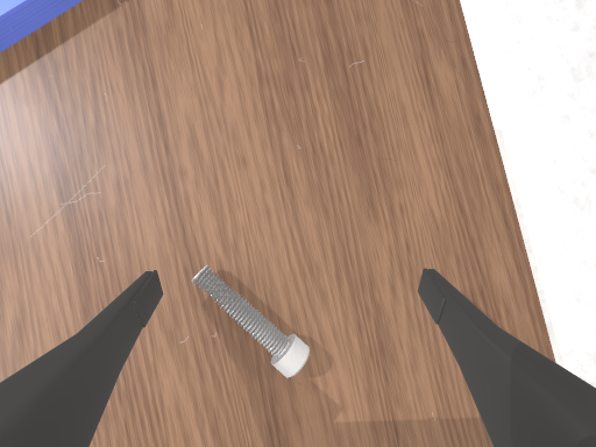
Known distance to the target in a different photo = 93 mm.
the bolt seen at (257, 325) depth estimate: 122 mm
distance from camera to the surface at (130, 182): 132 mm
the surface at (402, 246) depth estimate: 147 mm
